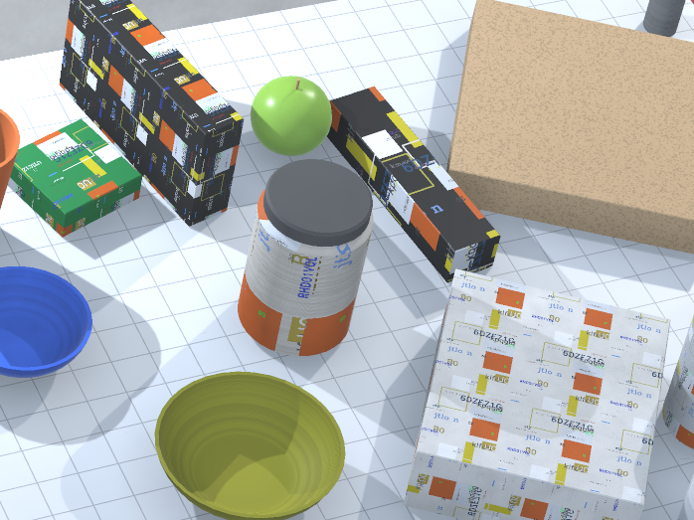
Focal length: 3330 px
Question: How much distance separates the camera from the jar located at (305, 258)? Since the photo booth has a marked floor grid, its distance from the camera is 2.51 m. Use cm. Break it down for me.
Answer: Distance = 251.0 cm, as given
Answer: 251.0 cm
